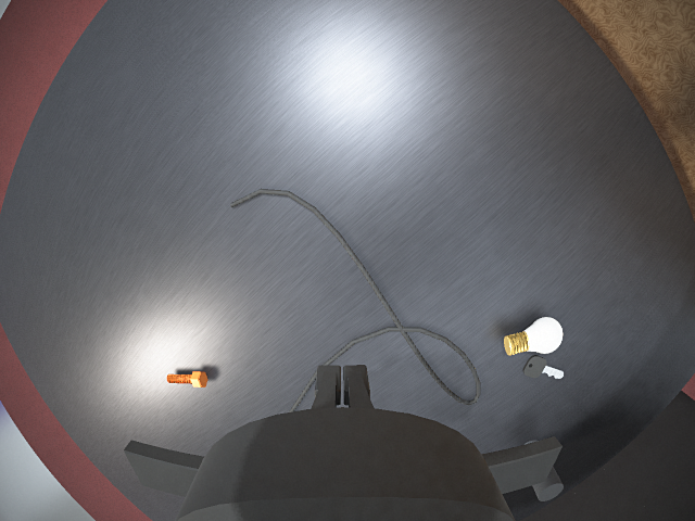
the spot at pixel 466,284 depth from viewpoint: 23.4 cm
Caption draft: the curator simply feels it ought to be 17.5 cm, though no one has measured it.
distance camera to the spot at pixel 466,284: 23.4 cm
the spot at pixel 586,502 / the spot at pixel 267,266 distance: 74.4 cm
